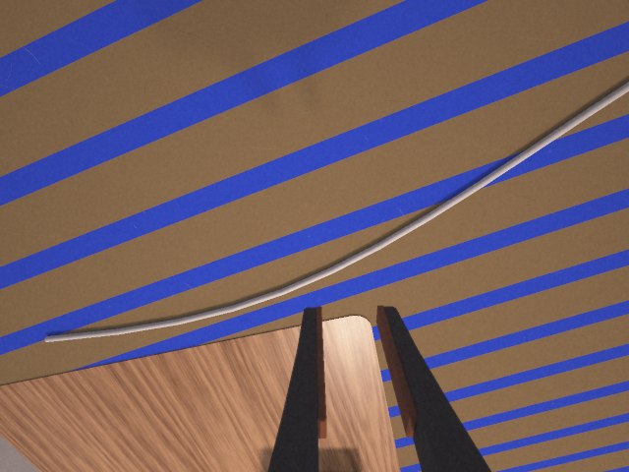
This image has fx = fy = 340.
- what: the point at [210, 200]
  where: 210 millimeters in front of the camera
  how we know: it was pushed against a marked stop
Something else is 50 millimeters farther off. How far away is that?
260 millimeters.
